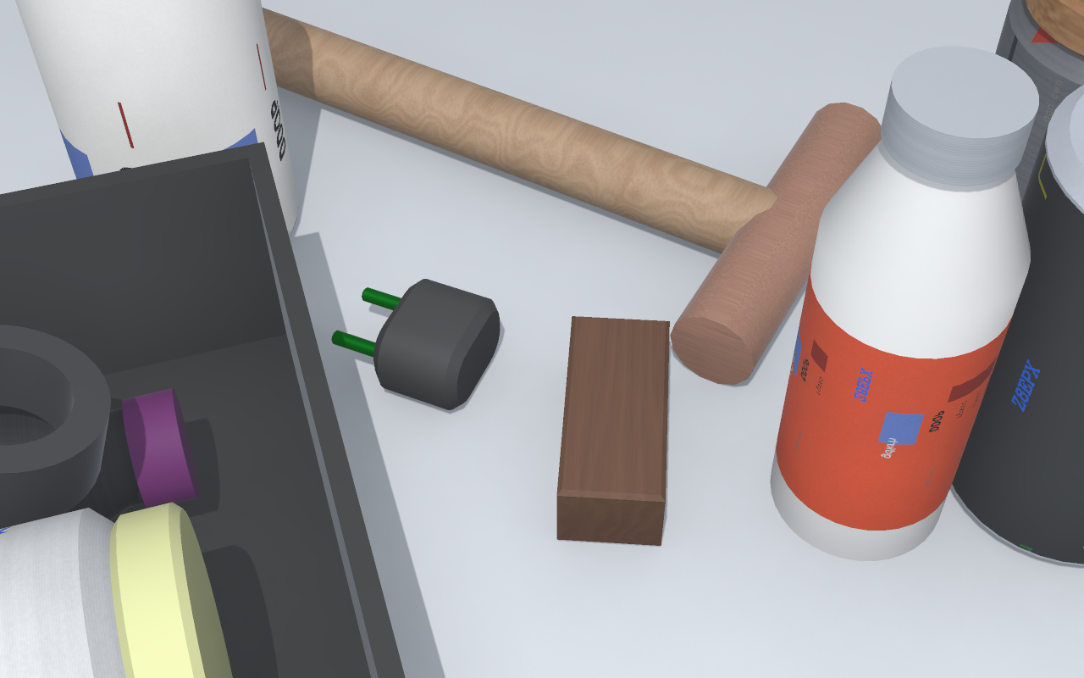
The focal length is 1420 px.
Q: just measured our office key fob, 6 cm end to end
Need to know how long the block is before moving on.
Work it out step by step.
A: Distance ≈ 39.7 cm
Edge pixels: (608, 542), (620, 318)
Apparent size = √((620 - 608)² + (542 - 318)²) = 224 px
Physical size = distance × apparent size / focal length = 39.7 × 224 / 1420 = 6.3 cm
